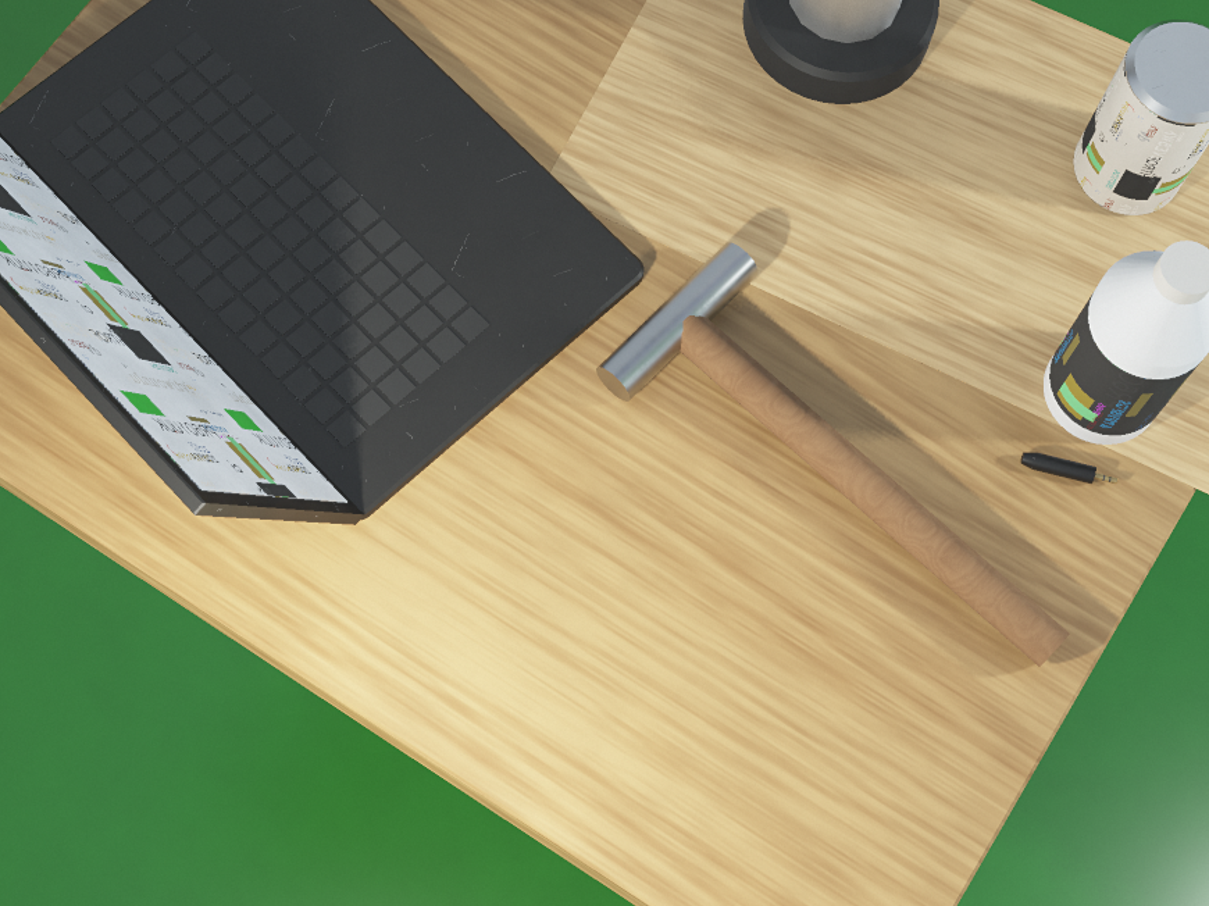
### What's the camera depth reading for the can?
about 1169mm

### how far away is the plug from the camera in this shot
about 1209mm

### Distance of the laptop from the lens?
about 1240mm

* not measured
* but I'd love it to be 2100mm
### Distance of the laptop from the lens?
about 1240mm

